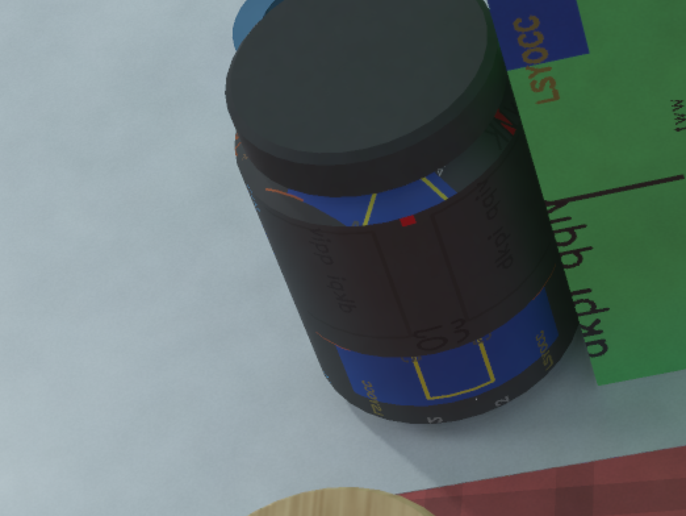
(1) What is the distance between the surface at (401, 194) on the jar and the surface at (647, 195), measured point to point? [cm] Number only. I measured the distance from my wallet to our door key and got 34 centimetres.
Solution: 5.9
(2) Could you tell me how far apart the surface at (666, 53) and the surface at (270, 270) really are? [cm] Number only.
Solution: 17.7
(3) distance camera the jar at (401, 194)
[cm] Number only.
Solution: 57.9
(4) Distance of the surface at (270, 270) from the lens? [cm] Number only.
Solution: 69.6
